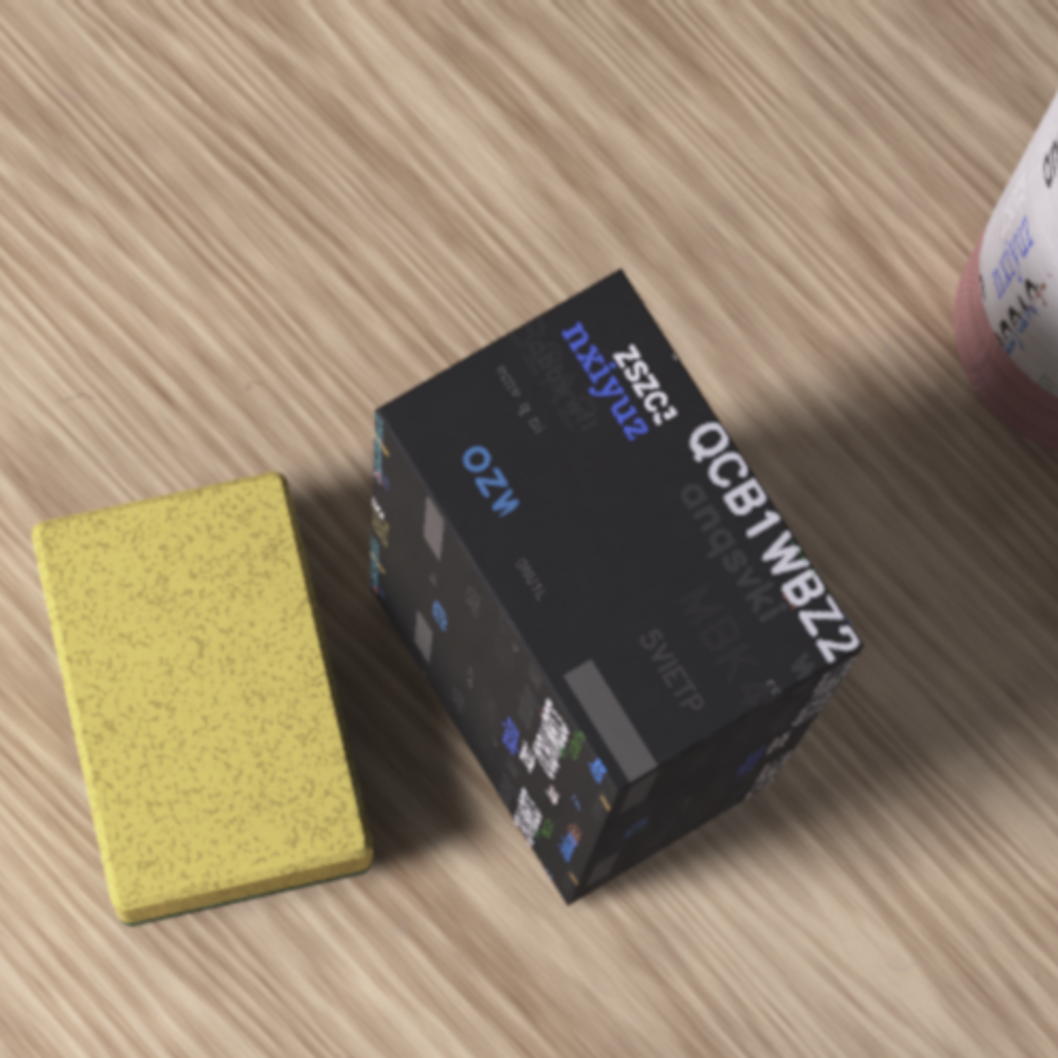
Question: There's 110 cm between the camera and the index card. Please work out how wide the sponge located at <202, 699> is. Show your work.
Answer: Depth ≈ 86.7 cm
Edge pixels: (75, 726), (331, 670)
Span in pixels = √((331 − 75)² + (726 − 670)²) = 262 px
Focal length ≈ 3370 px
Real span = depth × span in pixels / focal length = 86.7 × 262 / 3370 = 6.7 cm
